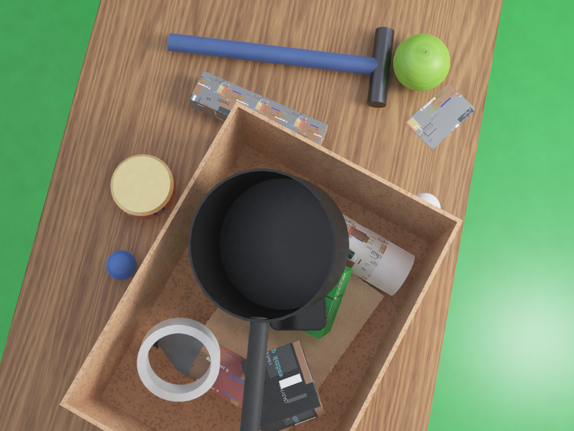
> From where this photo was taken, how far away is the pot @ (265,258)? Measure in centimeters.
~97.5 cm.
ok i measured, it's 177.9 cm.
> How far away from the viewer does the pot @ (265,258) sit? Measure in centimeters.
177.9 cm.
